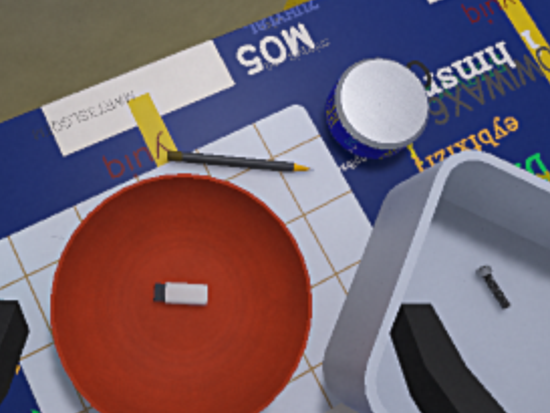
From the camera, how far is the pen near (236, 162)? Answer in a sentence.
Its depth is about 416 mm.

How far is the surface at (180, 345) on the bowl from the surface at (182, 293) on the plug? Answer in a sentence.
It's about 42 mm.

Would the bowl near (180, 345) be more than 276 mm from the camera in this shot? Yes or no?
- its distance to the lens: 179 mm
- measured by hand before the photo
no

